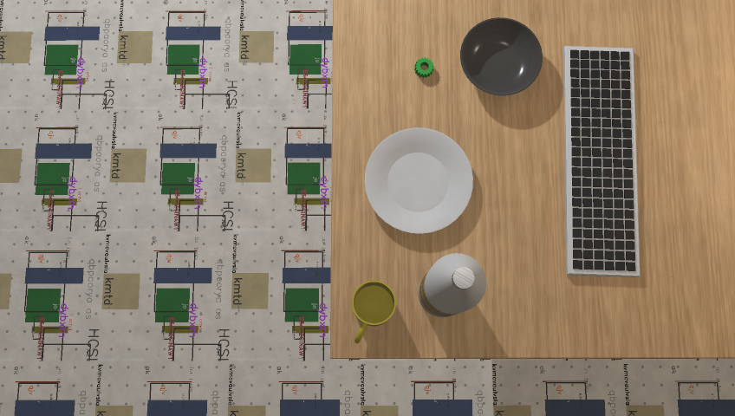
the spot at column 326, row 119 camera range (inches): 85.7
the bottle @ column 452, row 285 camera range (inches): 42.3
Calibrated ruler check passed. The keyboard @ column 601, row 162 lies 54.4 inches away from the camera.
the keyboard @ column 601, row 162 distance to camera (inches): 54.4
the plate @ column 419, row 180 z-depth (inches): 54.7
